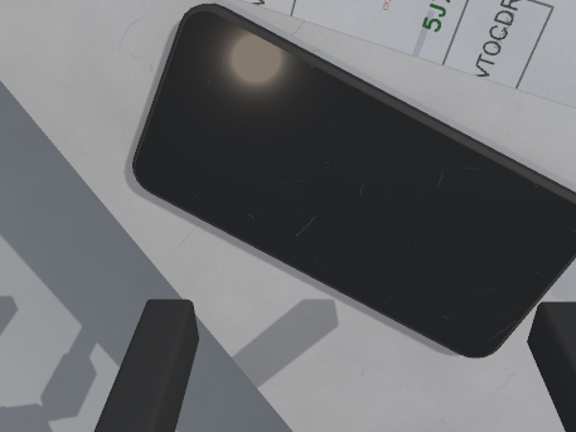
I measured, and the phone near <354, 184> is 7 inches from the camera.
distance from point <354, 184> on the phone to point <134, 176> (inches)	3.4
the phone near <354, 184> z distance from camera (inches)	7
